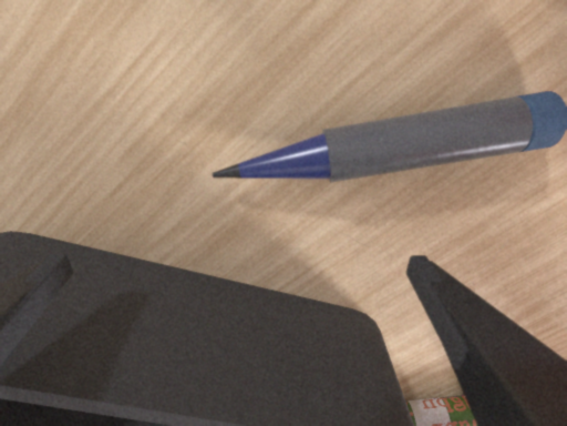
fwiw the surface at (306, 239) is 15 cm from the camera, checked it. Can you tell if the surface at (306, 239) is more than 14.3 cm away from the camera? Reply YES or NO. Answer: YES.
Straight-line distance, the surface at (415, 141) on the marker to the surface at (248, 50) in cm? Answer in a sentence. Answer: The segment joining the surface at (415, 141) on the marker and the surface at (248, 50) has a length of 6.4 cm.
